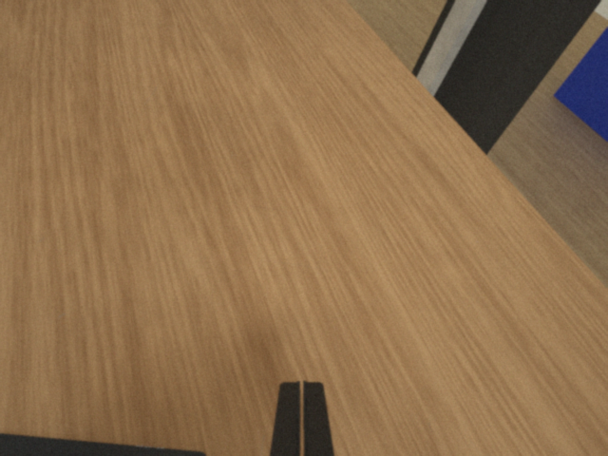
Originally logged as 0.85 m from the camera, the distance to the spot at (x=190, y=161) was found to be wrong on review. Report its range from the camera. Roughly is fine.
0.26 m.
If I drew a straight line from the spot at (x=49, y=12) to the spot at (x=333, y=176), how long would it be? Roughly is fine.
0.26 m.
